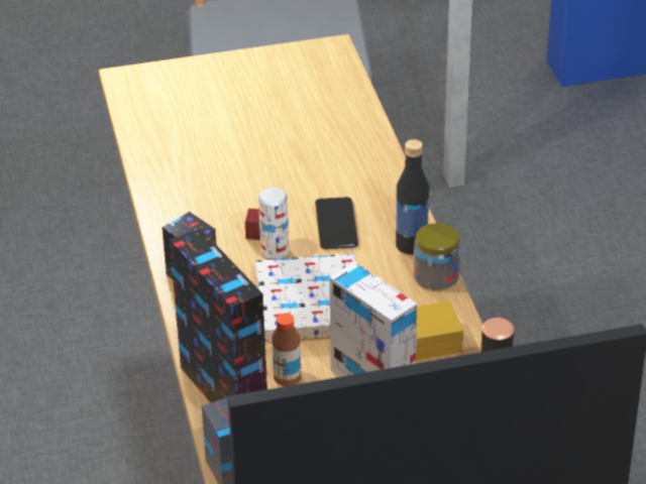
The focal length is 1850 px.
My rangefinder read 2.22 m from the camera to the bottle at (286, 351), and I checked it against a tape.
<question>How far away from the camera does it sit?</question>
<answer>2.22 m</answer>
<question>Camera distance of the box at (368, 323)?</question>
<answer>2.16 m</answer>
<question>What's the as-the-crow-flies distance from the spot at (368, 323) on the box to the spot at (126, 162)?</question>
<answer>0.6 m</answer>
